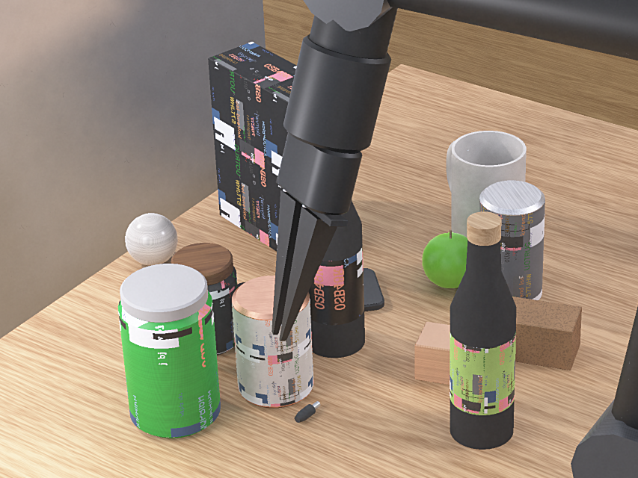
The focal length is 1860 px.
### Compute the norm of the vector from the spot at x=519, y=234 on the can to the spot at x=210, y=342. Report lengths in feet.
1.1 ft

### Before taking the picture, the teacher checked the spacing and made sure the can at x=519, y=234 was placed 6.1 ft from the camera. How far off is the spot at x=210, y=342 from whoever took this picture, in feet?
5.6 ft

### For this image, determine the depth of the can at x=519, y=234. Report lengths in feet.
6.1 ft

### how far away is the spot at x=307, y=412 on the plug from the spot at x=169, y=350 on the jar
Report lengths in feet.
0.5 ft

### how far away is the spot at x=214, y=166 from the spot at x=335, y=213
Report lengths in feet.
3.5 ft

